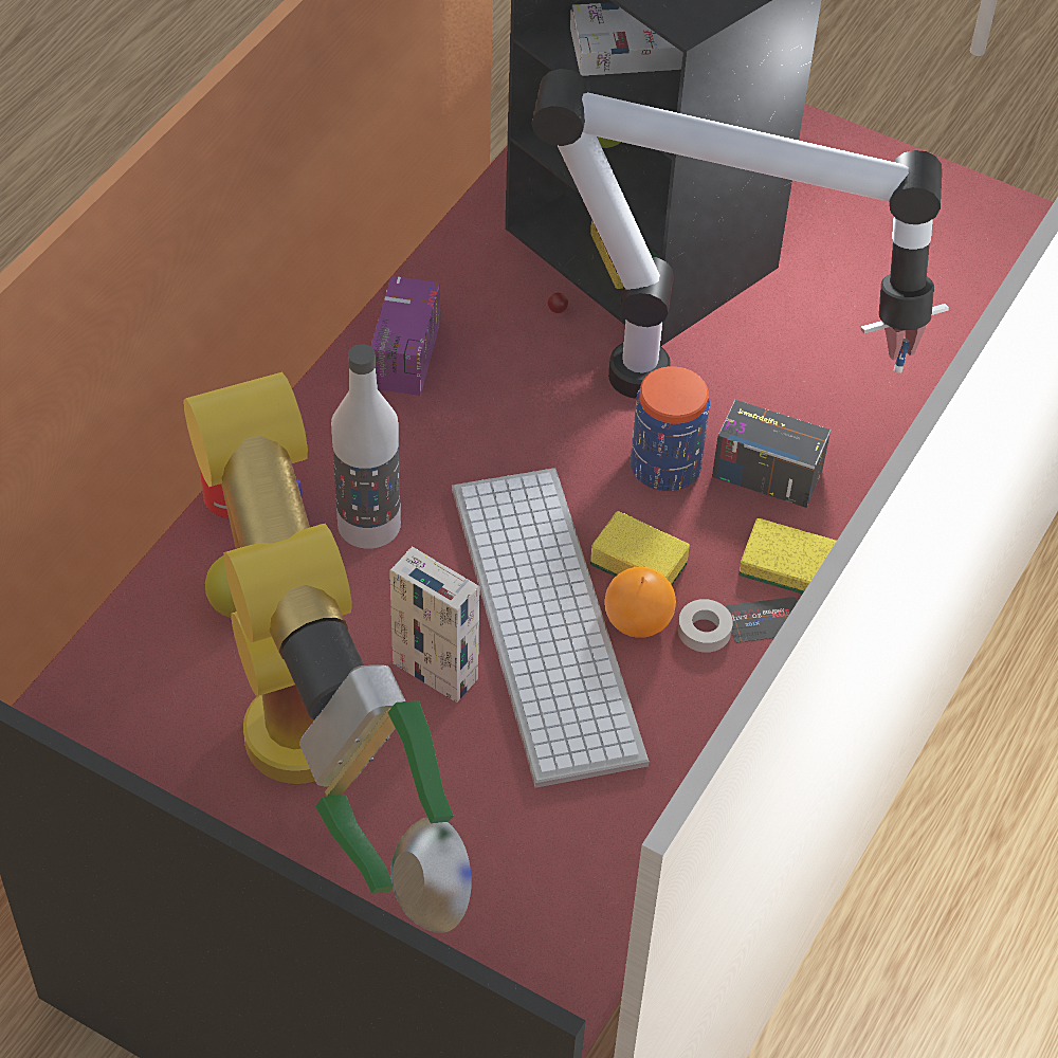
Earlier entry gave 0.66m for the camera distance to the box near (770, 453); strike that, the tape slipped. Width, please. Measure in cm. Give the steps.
Distance from the camera: about 272.9 cm
Opposite edges: (717, 436), (822, 470)
Apparent size = sqrt((822 - 717)^2 + (470 - 436)^2) = 110 px
Focal length: about 2270 px
Physical size = distance from the camera * apparent size / focal length = 272.9 * 110 / 2270 = 13.2 cm
